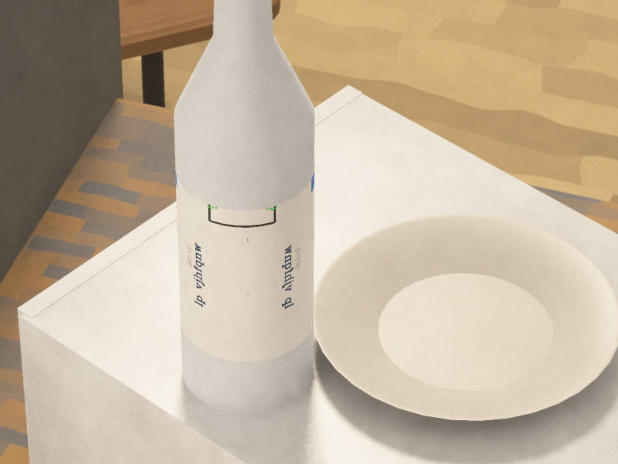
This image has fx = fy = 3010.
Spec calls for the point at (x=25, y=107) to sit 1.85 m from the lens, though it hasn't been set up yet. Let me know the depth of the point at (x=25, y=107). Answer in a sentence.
It's roughly 2.21 m from the lens.
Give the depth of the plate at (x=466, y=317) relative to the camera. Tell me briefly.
1.77 m or so.
